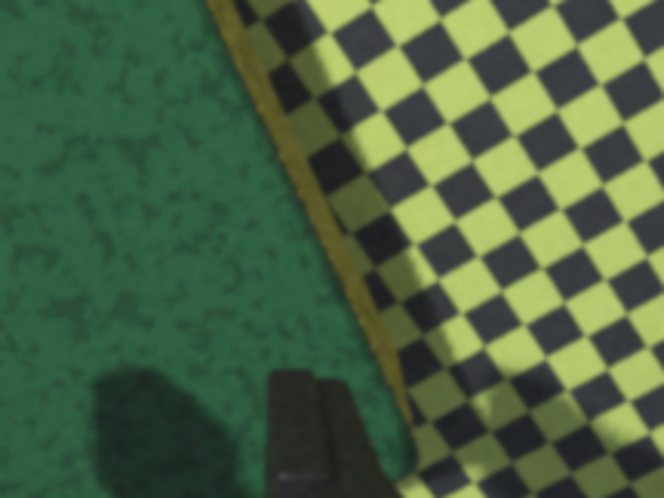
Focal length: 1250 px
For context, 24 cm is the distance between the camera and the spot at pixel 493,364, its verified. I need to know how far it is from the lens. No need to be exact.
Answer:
24 cm.
